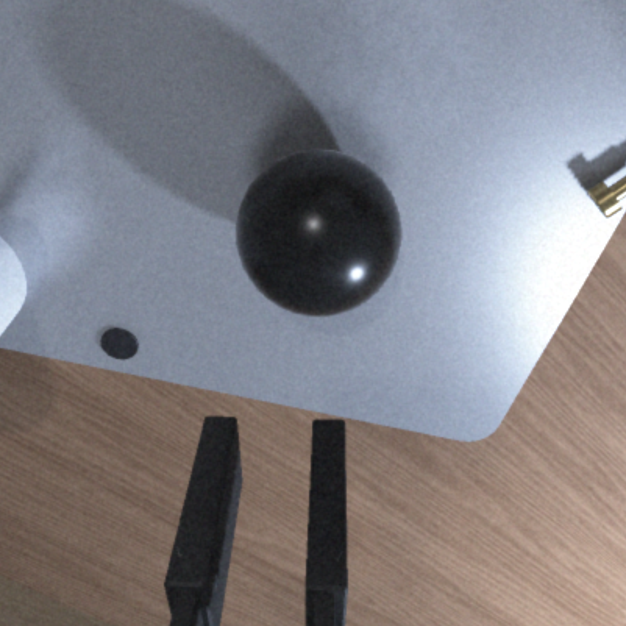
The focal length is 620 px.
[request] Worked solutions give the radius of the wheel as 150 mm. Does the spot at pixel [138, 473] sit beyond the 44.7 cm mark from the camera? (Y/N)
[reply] N
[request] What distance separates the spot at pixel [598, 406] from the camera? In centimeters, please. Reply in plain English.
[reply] About 34.2 cm from the camera.
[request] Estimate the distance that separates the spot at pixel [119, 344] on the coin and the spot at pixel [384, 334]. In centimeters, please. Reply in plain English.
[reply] About 13.7 cm apart.
